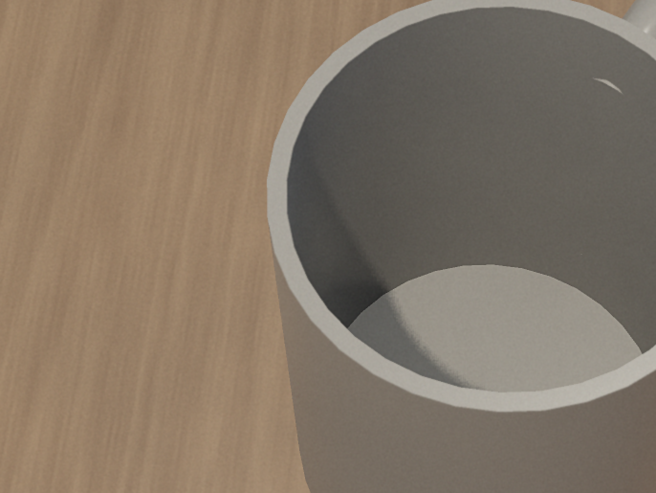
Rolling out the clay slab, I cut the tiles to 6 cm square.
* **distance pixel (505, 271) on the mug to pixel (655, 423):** 9 cm.
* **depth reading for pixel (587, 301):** 39 cm.
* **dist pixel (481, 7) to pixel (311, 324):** 6 cm.
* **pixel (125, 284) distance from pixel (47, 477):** 4 cm.
